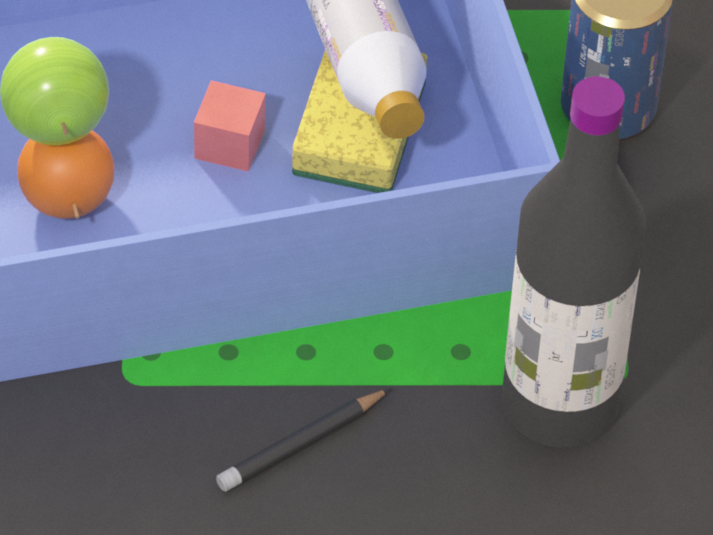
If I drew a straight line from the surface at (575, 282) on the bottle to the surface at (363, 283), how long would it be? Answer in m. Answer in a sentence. Going straight from the surface at (575, 282) on the bottle to the surface at (363, 283) covers 0.21 m.
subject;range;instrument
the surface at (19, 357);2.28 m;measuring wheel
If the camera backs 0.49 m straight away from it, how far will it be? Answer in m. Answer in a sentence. That would be 2.77 m.
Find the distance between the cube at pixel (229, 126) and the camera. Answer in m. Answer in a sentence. Relative to the camera, the cube at pixel (229, 126) sits at a depth of 2.38 m.
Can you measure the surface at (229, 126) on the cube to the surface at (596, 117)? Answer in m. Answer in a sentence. Going straight from the surface at (229, 126) on the cube to the surface at (596, 117) covers 0.39 m.
